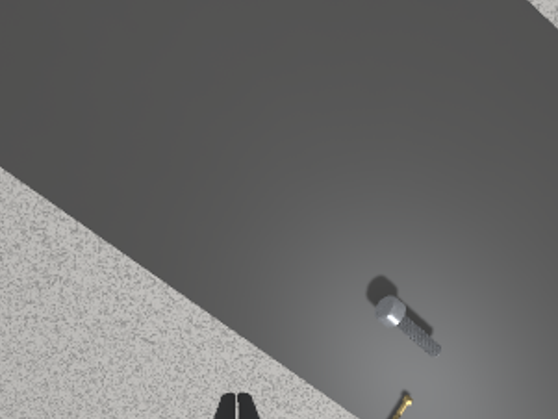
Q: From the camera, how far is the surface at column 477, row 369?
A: 34.8 cm
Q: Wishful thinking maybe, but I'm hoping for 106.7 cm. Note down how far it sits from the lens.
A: 34.8 cm
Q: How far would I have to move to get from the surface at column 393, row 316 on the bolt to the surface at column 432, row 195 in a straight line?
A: 6.5 cm
